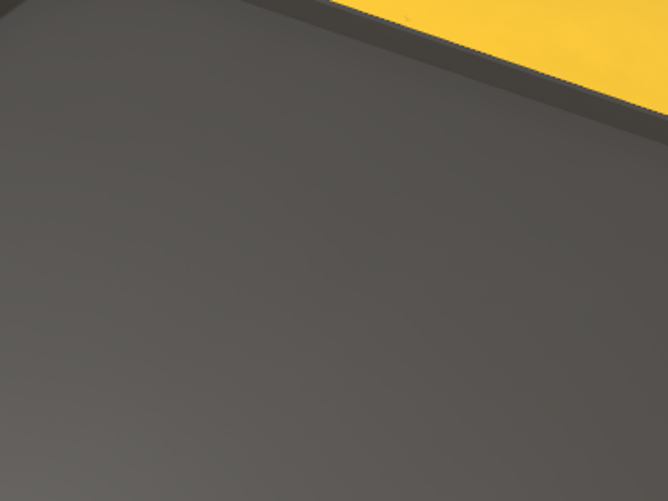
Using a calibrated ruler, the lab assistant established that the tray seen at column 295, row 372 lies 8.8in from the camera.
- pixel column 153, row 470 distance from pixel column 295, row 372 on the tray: 1.9in.
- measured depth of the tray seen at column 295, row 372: 8.8in.
